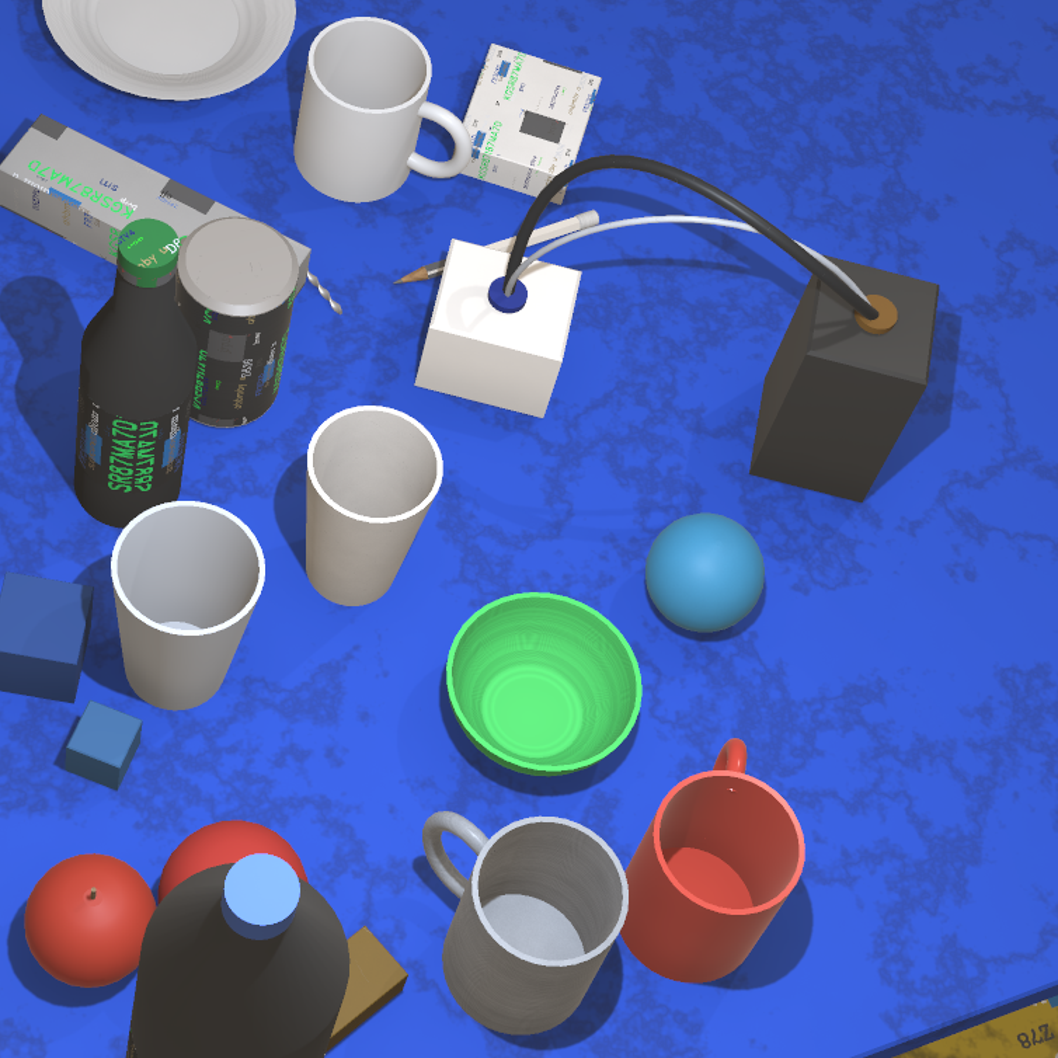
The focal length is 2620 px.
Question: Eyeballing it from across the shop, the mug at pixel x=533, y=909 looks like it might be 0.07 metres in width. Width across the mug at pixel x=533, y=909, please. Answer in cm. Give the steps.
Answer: Distance ≈ 130.3 cm
Endpoints: (451, 923), (622, 923)
Size in pixels = 622 − 451 = 171 px
Actual size = distance × size in pixels ÷ focal length = 130.3 × 171 ÷ 2620 = 8.5 cm
